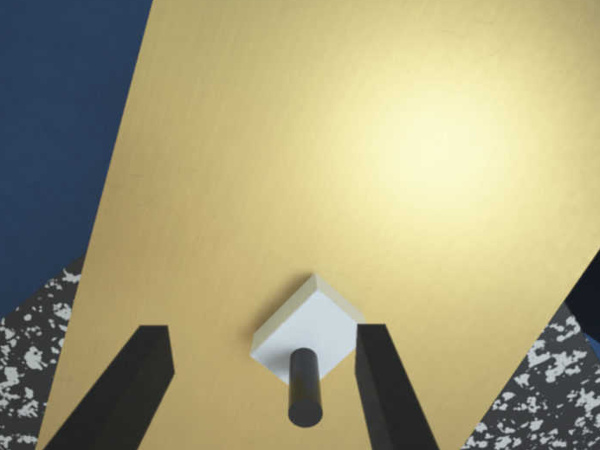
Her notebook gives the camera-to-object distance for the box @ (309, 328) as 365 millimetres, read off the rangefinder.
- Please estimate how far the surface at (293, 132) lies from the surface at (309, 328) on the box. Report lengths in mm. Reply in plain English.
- Straight line: 213 millimetres.
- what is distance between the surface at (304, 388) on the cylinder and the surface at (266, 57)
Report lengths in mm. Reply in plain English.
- I get 326 millimetres.
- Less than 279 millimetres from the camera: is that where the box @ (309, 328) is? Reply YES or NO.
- NO
